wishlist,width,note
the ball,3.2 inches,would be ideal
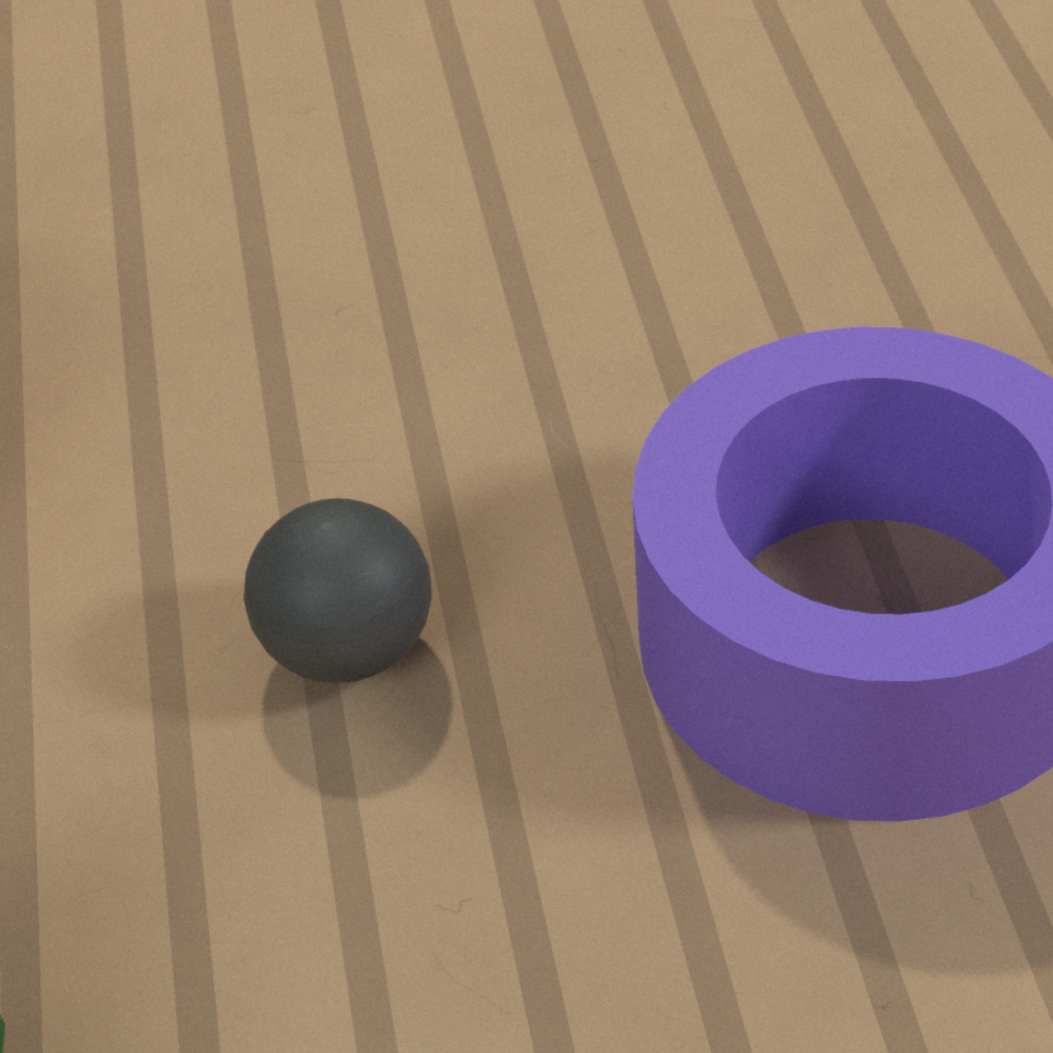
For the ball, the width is 1.6 inches.
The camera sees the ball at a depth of 19.4 inches.
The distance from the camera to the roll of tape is 18.1 inches.
